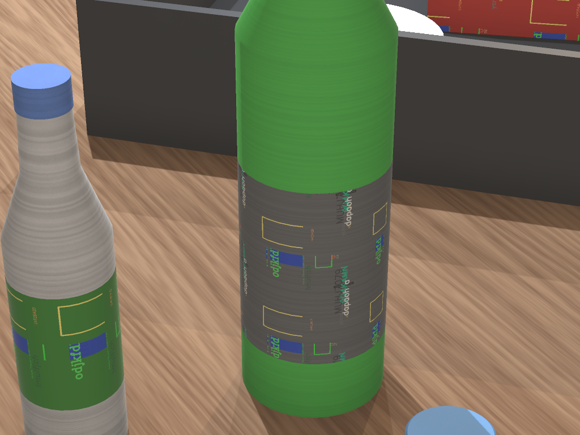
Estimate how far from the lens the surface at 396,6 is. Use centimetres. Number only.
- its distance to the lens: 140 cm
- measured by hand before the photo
140
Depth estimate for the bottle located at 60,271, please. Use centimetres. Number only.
77.3
